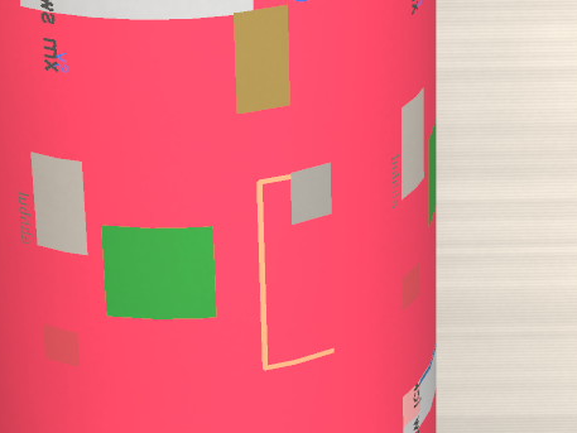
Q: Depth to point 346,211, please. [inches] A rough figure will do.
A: Around 14 inches.
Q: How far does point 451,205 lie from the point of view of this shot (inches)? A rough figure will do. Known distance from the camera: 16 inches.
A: 16 inches.
